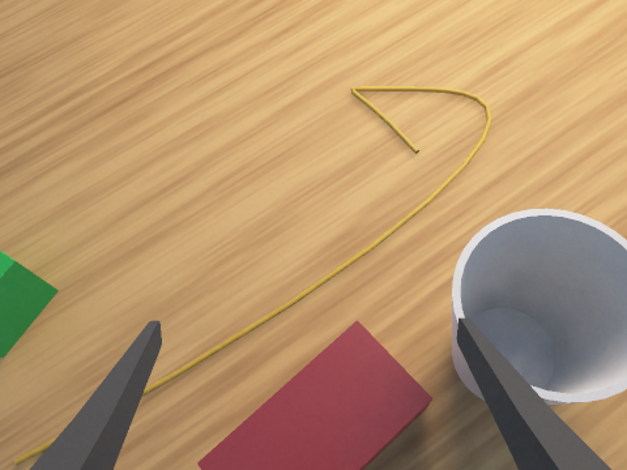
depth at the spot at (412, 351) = 293 mm.
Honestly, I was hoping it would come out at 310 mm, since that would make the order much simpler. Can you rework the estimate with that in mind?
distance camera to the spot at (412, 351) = 293 mm.
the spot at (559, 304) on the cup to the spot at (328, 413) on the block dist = 118 mm.
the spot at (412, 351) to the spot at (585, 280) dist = 91 mm.
